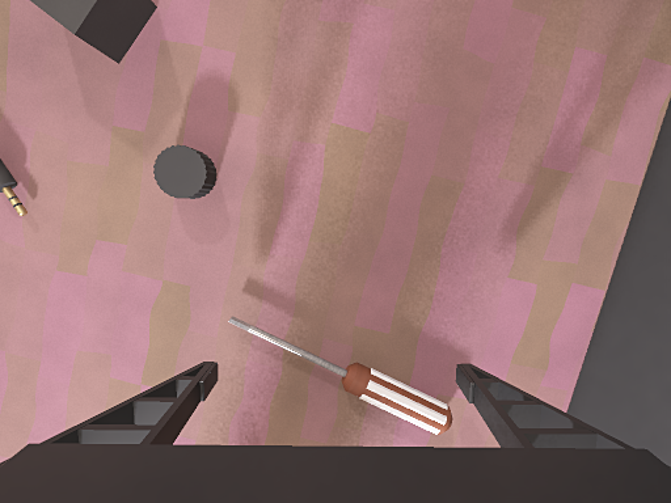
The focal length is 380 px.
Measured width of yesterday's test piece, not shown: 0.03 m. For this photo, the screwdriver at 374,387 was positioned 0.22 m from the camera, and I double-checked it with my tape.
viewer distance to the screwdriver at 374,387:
0.22 m
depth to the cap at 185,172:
0.2 m
